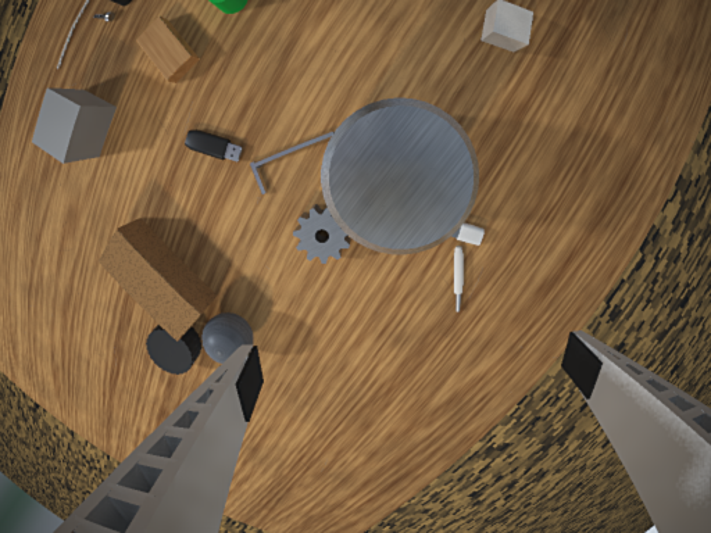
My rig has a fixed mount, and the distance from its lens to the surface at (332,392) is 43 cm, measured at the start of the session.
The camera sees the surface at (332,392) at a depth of 43 cm.
